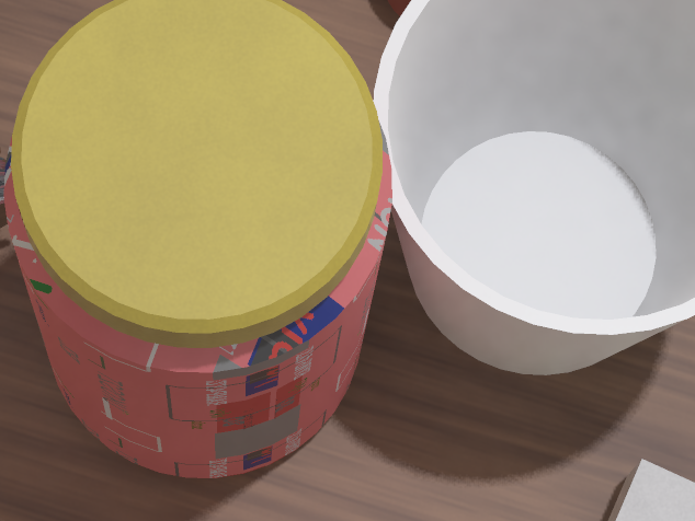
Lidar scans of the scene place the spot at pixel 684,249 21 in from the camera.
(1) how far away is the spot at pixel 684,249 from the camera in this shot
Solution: 21 in.
